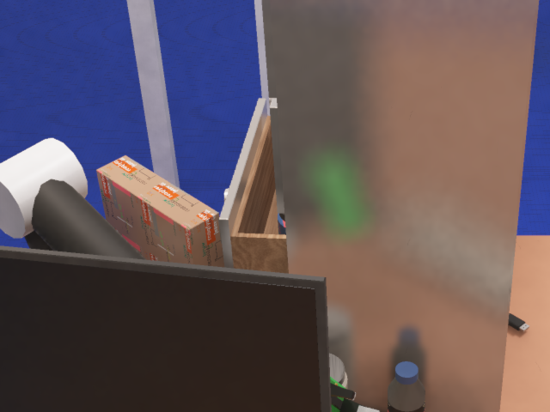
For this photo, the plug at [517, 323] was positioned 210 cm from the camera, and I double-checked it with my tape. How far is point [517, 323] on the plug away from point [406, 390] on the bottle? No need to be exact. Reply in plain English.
It comes to 42 cm.

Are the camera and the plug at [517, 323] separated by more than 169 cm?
yes

